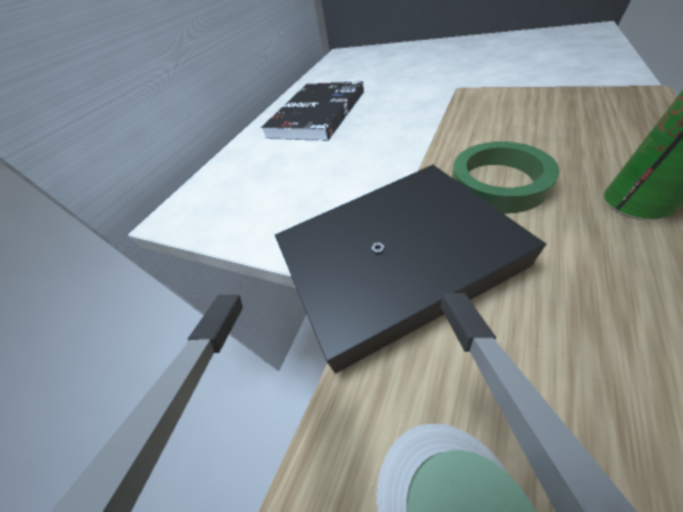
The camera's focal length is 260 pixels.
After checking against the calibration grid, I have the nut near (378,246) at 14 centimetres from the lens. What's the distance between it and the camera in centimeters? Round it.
14 centimetres
